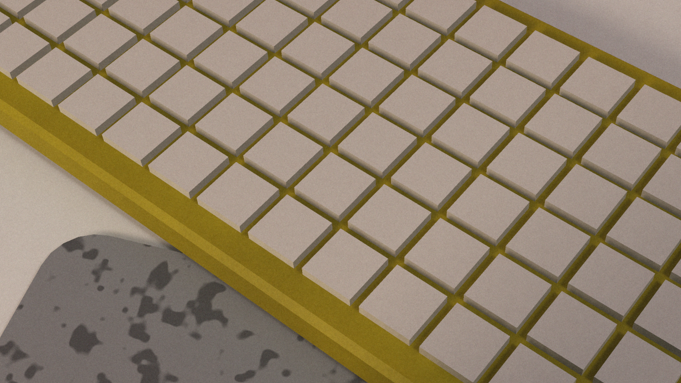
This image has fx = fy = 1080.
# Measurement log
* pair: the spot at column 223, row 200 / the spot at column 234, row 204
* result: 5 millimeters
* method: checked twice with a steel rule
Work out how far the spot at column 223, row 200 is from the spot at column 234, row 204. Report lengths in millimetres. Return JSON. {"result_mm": 5}
